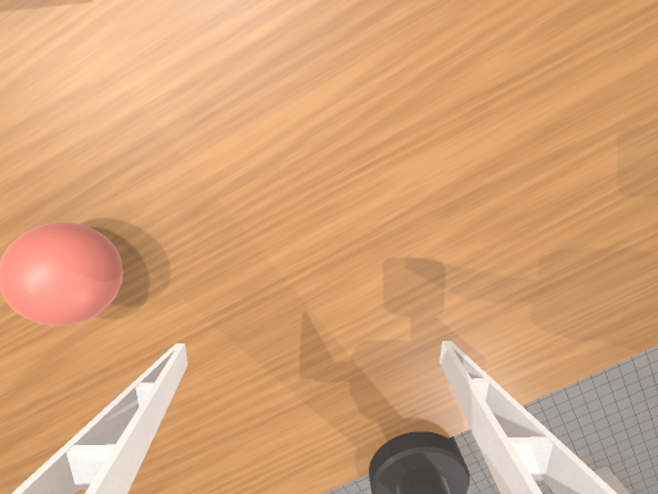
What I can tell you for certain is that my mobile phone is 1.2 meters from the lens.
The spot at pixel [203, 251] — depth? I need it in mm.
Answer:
The depth is 288 millimeters.
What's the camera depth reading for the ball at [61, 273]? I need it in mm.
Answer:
Estimated at 225 millimeters.
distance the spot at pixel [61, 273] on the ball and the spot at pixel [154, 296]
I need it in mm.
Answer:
Straight line: 79 millimeters.
